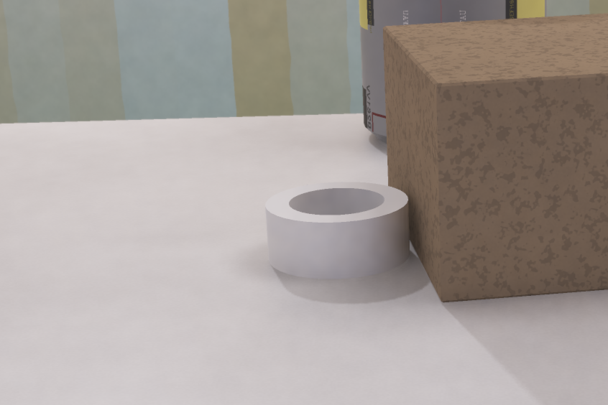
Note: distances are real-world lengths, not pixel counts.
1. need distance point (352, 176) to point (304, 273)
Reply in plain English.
My estimate is 4.8 in.
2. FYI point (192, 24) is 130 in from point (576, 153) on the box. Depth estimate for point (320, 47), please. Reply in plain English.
Depth: 140.5 in.
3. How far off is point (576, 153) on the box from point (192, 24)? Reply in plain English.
130 in, going by the figure you gave.
